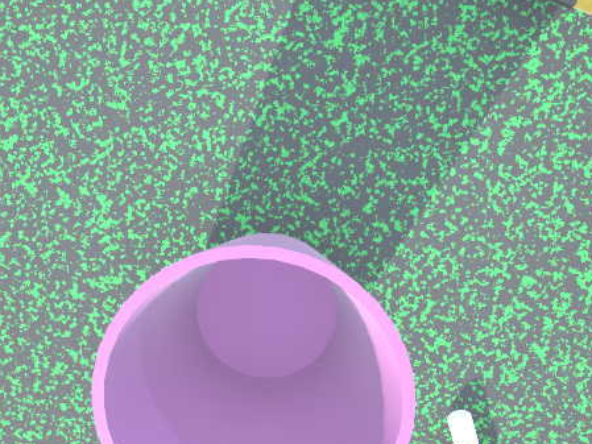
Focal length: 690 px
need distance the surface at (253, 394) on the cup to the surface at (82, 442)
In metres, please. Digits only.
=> 0.072
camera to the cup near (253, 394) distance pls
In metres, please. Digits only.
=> 0.231
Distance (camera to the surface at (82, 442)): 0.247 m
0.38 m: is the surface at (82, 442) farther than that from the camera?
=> no
